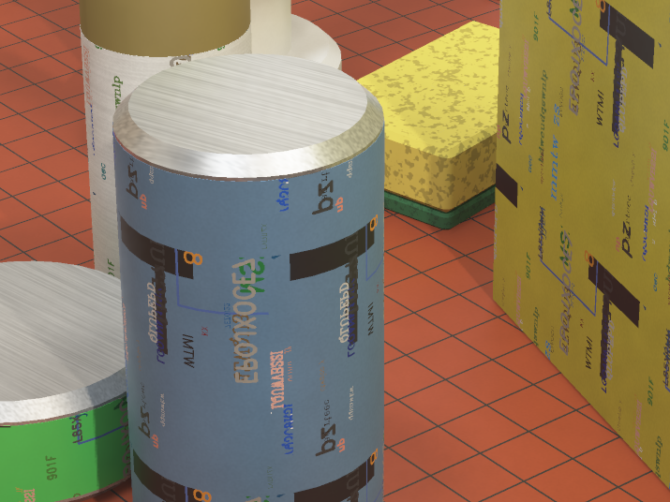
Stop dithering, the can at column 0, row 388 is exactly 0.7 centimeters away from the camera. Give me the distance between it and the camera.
0.7 centimeters can't be right. It looks like about 66.4 centimeters.
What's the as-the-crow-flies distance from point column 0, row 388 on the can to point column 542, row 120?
17.1 centimeters
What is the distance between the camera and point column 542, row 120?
71.5 centimeters
